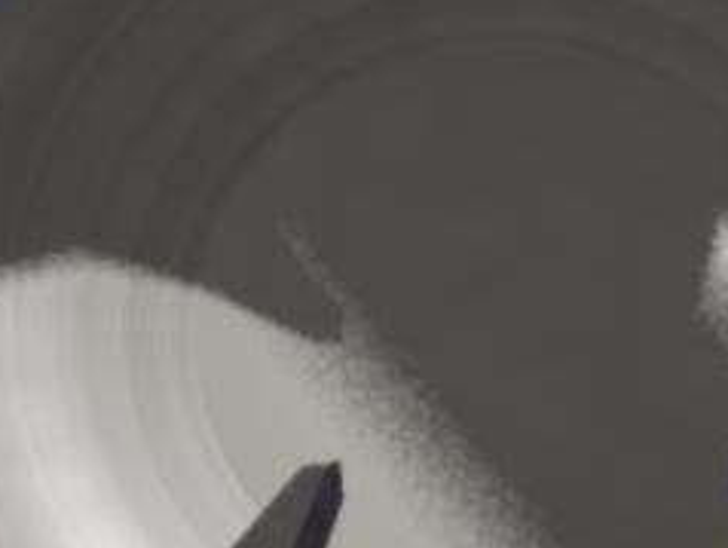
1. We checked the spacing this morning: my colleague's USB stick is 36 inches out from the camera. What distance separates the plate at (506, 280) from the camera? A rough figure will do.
6 inches
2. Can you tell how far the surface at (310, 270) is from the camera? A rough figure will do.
7 inches
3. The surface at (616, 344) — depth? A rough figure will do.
6 inches
